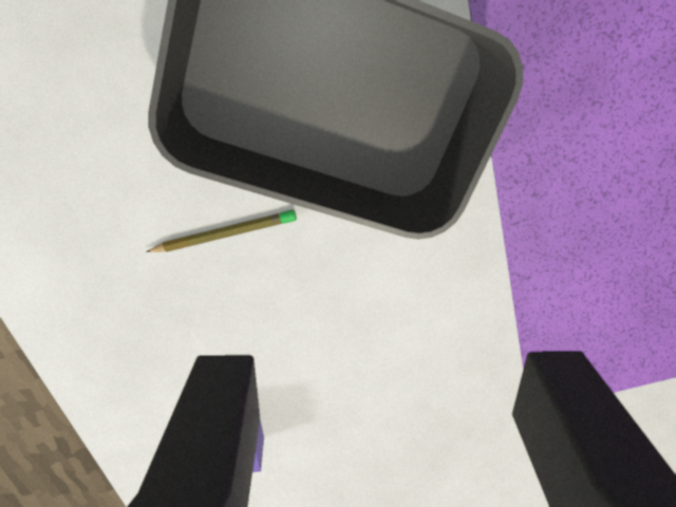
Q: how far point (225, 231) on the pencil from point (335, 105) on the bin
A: 0.109 metres.
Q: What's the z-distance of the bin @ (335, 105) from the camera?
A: 0.306 metres.
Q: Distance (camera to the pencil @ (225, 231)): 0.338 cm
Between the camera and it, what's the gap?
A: Roughly 0.338 metres. The 0.338 cm figure must have the wrong number or unit.
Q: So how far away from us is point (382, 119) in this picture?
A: 0.312 metres.
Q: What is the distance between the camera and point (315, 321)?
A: 0.383 metres.
